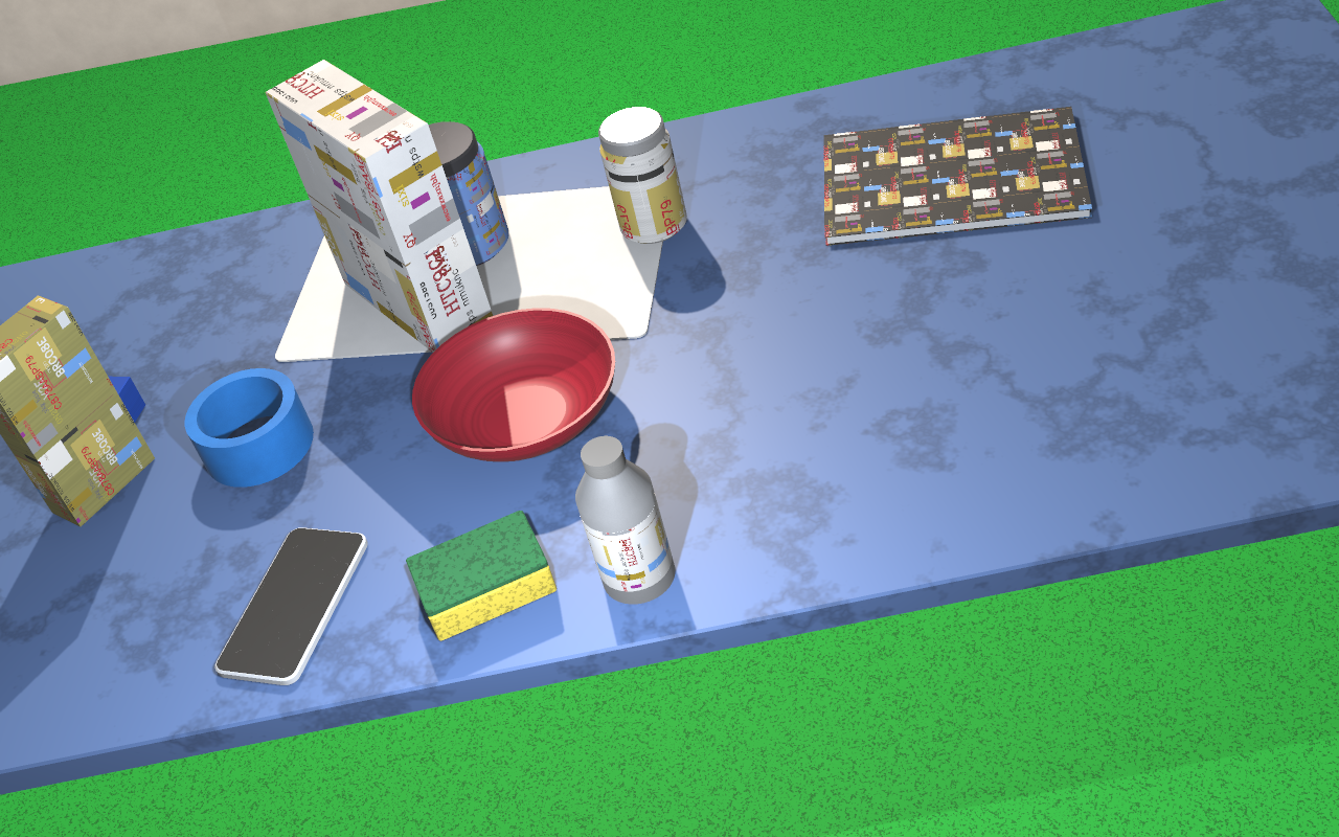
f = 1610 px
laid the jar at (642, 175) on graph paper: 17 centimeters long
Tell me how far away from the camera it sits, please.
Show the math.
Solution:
True size ~ 17.0 cm (from the question)
Edge pixels: (626, 108), (659, 241)
Size in the image = sqrt((659 - 626)**2 + (241 - 108)**2) = 137 px
Depth = focal length * true size / size in the image = 1610 * 17.0 / 137 = 199.8 cm
